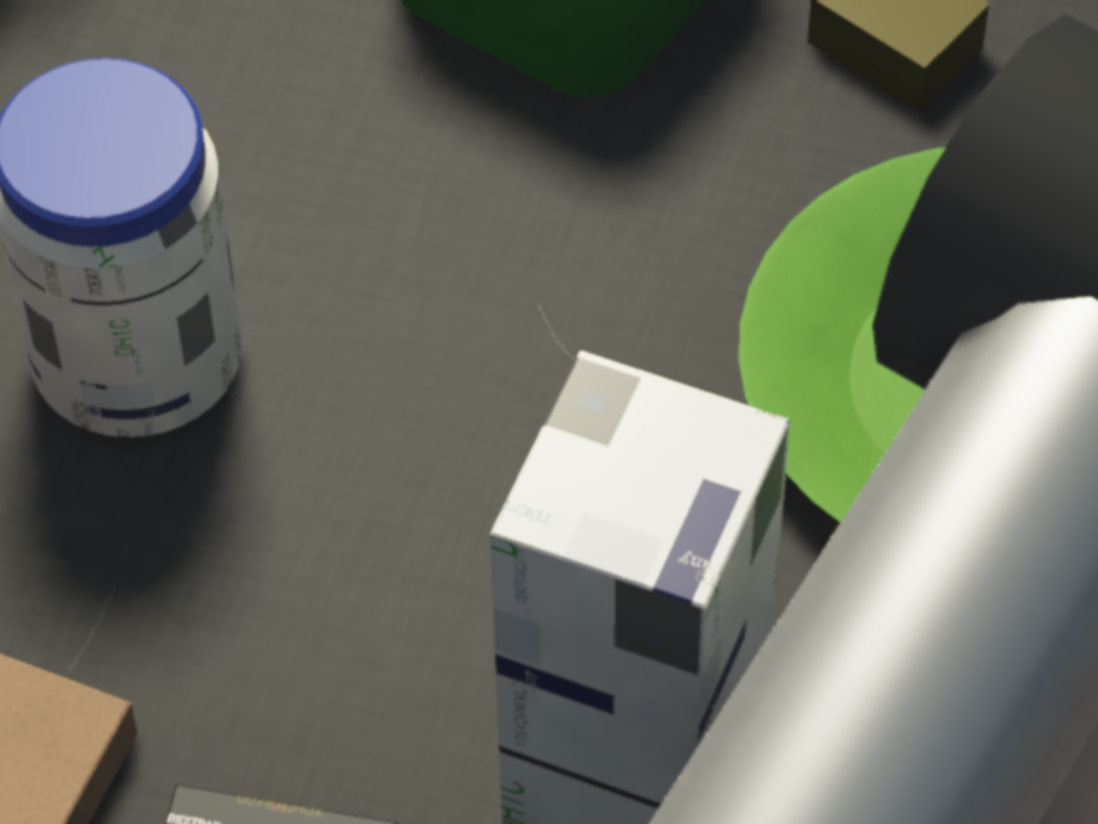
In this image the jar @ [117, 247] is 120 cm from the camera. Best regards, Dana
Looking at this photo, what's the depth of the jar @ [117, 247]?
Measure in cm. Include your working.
Distance from the camera = 120.0 cm (from the question)
Answer: 120.0 cm
